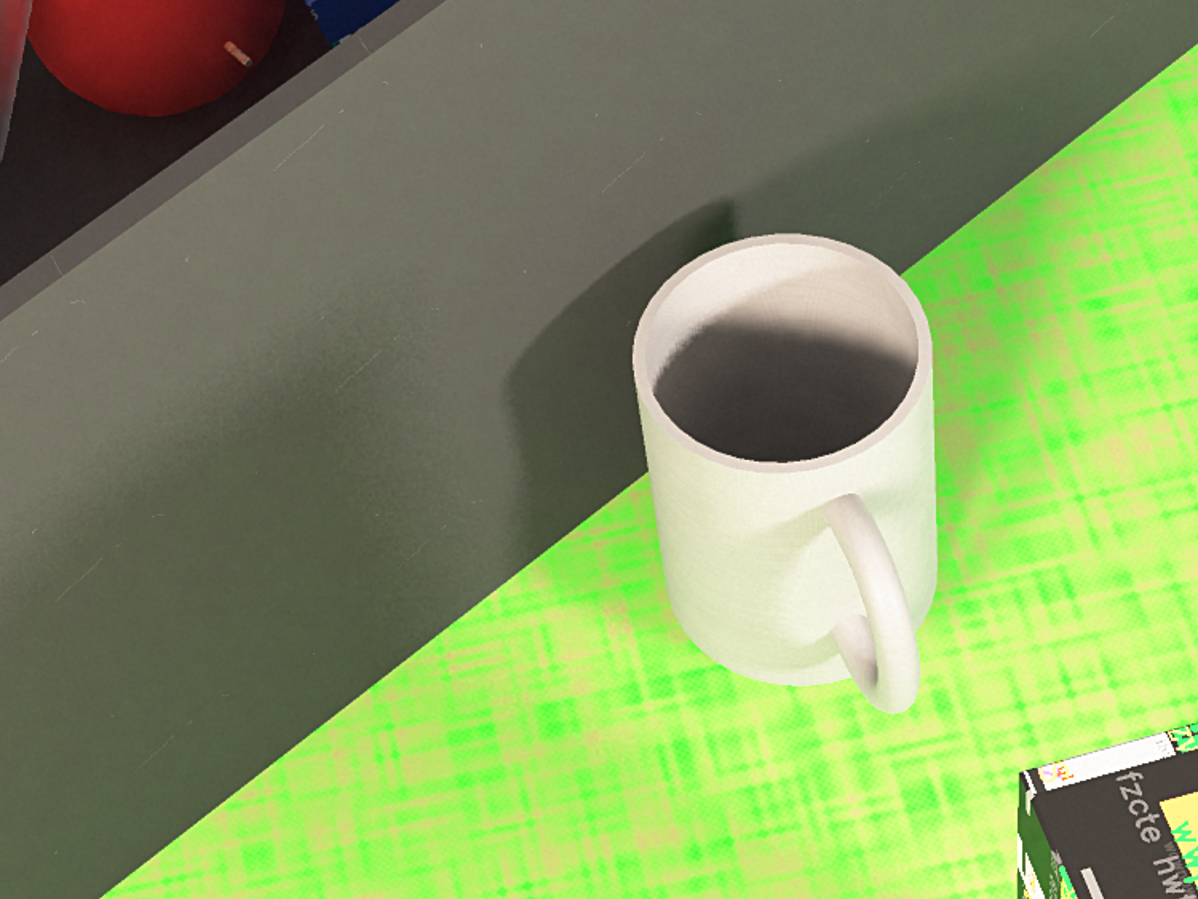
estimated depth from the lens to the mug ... 30.7 inches.
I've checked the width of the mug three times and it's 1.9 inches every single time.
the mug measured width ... 1.9 inches.
